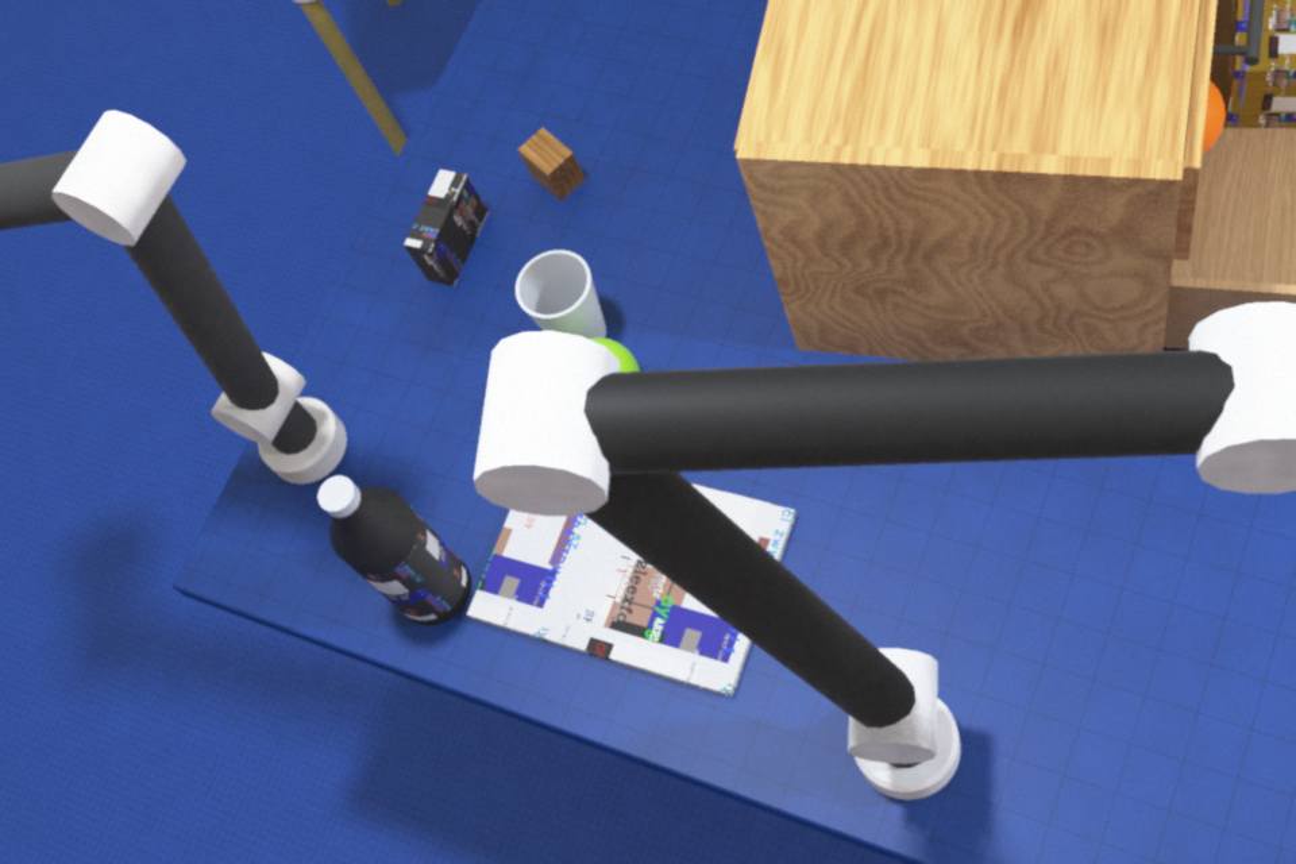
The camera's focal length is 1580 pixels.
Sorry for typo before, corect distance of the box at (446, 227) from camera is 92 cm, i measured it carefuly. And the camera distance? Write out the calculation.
Depth = 92.0 cm, as given
So the depth is 92.0 cm.
